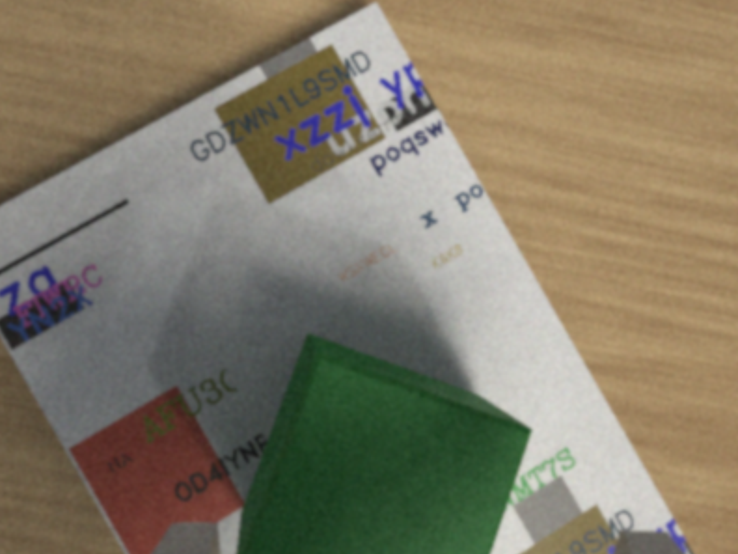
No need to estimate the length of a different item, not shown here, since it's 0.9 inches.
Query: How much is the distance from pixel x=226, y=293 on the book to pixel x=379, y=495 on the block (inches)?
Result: ~2.6 inches.
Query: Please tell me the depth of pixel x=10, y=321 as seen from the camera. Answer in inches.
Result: ~7.7 inches.
